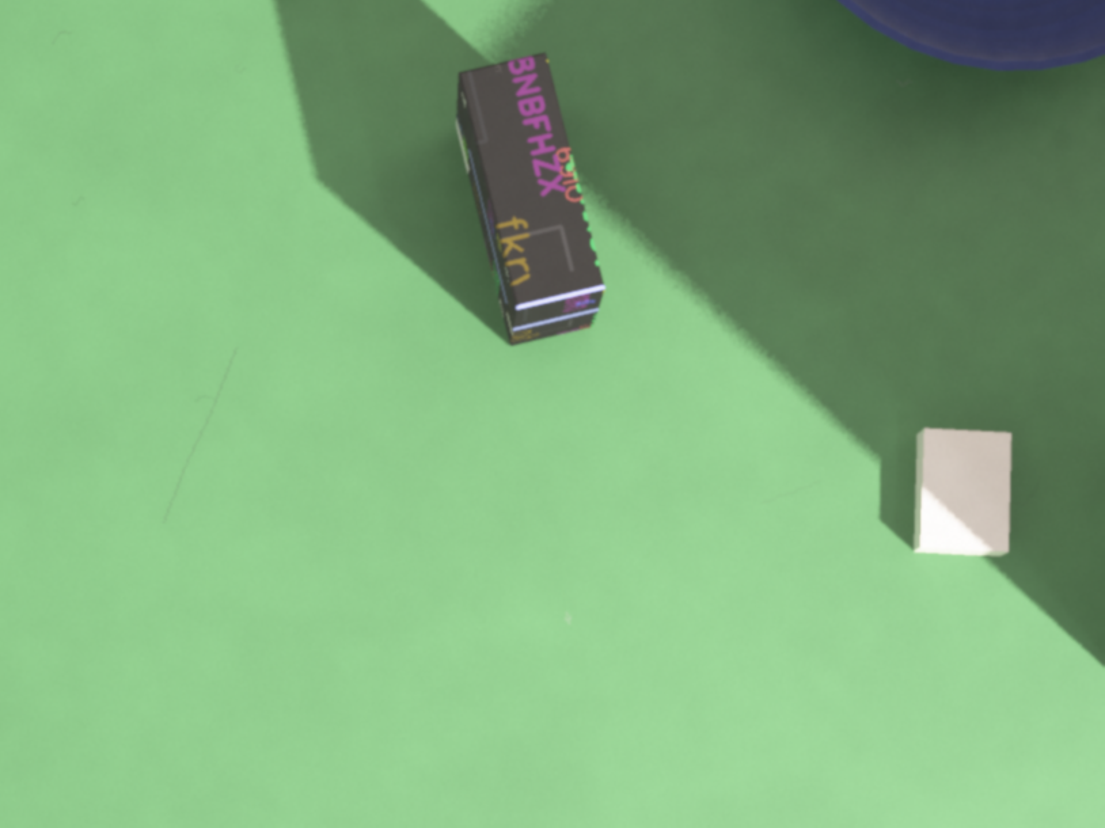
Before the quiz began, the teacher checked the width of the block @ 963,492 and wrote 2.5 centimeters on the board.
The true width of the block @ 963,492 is 2.5 centimeters.
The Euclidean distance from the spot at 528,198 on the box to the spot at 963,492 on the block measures 14.9 centimeters.
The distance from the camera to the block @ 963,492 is 99.5 centimeters.
